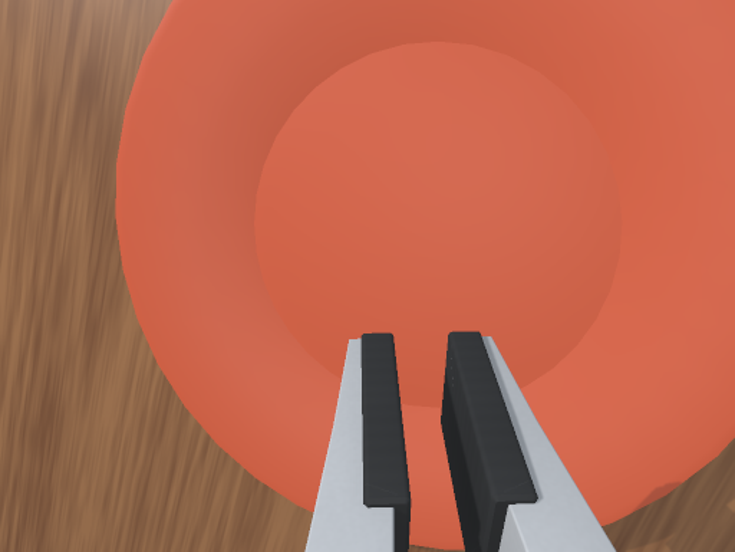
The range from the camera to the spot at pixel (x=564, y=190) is 148 millimetres.
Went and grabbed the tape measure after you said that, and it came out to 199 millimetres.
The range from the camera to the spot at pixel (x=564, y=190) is 199 millimetres.
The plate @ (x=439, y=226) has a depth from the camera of 214 millimetres.
